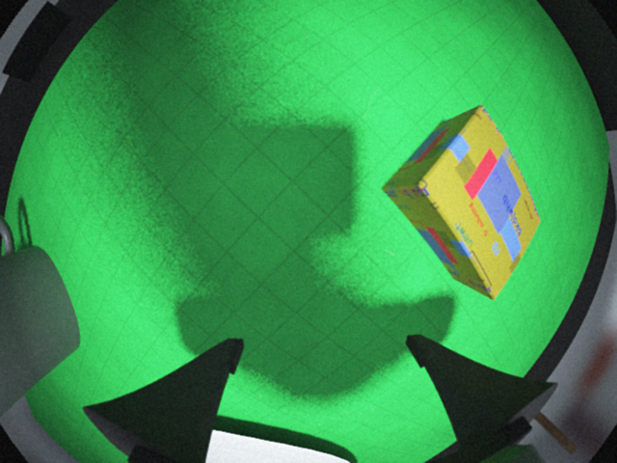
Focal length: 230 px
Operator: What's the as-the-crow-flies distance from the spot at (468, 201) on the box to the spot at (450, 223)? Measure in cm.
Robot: 1.1 centimetres
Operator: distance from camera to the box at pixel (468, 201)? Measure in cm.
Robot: 6.2 centimetres
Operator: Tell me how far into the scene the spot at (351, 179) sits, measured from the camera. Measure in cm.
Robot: 9 centimetres
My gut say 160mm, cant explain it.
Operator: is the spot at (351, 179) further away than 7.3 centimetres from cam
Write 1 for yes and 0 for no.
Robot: 1
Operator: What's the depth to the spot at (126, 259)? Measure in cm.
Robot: 8.8 centimetres
